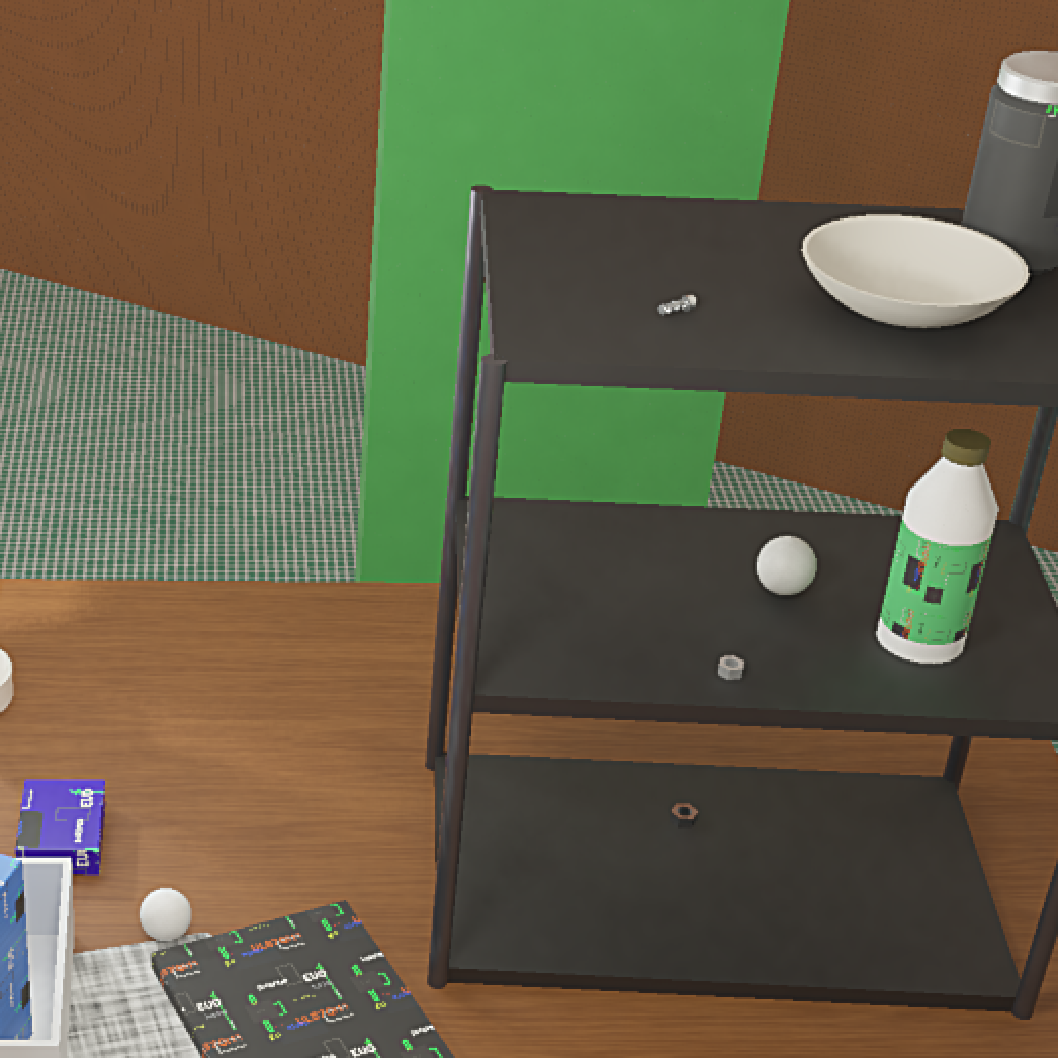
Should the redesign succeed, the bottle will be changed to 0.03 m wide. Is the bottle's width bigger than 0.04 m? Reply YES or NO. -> YES
